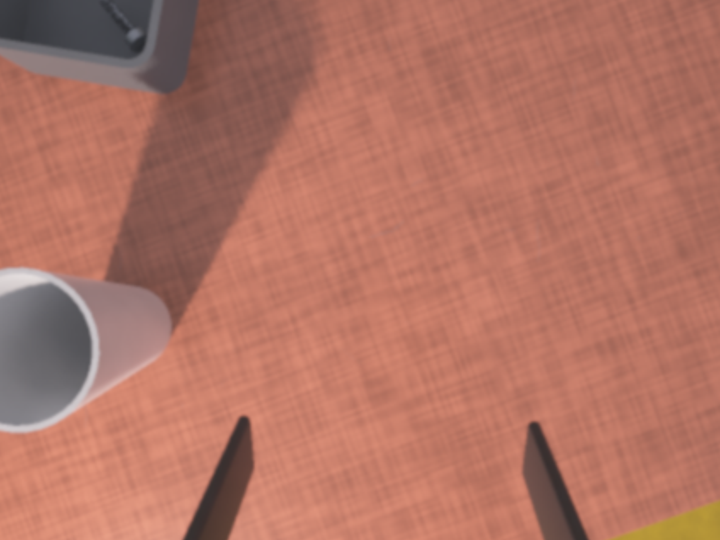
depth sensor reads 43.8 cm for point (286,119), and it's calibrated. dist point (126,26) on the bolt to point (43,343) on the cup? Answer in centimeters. 25.8 cm.
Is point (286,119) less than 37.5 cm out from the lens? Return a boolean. False
